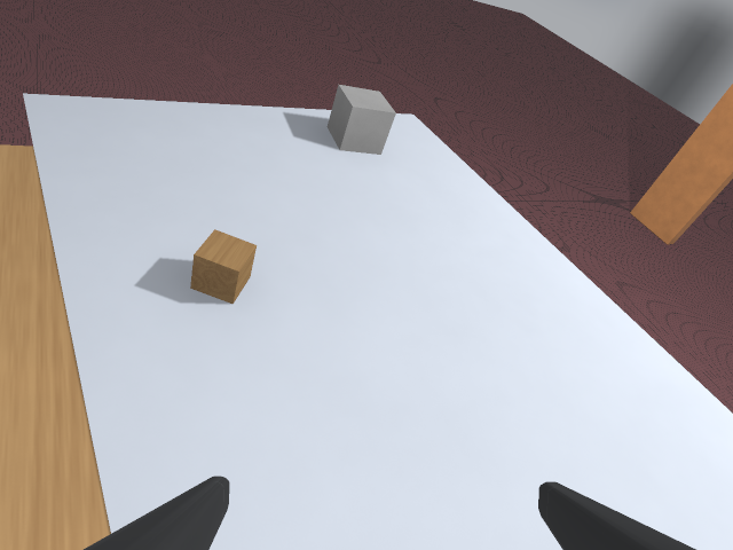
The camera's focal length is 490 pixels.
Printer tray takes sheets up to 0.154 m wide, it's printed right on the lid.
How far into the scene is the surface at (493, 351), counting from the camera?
about 0.37 m
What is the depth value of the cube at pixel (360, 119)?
about 0.513 m
